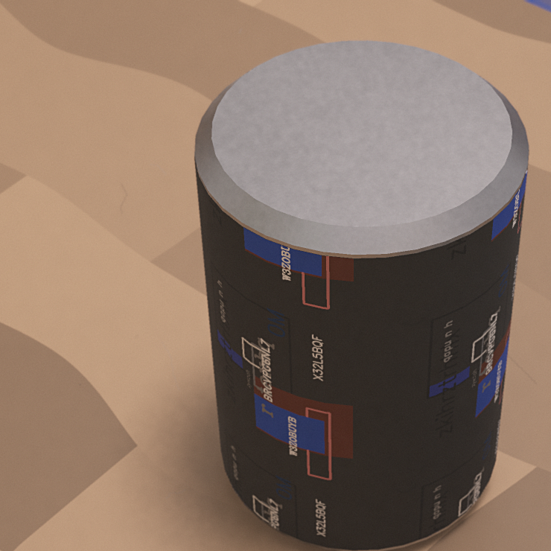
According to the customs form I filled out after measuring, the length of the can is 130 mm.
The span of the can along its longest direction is 130 mm.
